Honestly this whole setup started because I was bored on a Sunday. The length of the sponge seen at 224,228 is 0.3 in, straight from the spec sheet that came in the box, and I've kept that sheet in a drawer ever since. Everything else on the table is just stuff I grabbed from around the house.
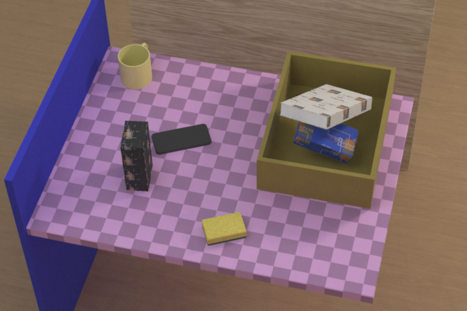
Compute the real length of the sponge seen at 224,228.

0.3 in can't be right. It looks like about 0.3 feet.

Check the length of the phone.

Approximately 0.5 feet.

